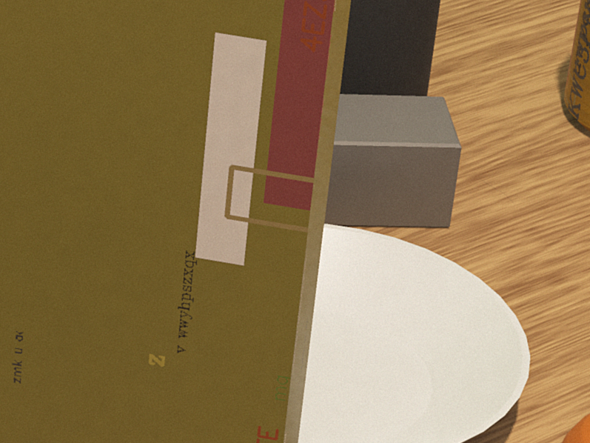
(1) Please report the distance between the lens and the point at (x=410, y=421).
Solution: 102.6 cm
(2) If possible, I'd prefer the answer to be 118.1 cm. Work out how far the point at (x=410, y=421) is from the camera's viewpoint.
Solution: 102.6 cm
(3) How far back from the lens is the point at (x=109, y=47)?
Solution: 80.7 cm
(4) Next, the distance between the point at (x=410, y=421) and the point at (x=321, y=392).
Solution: 3.9 cm
